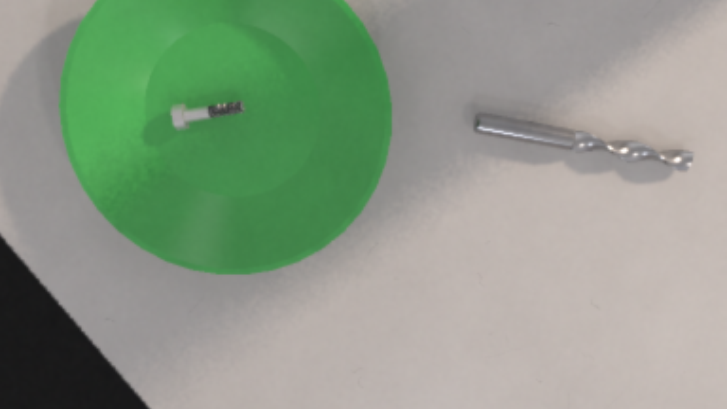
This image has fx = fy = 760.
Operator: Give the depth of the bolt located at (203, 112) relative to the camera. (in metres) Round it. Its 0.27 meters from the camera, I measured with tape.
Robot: 0.27 meters
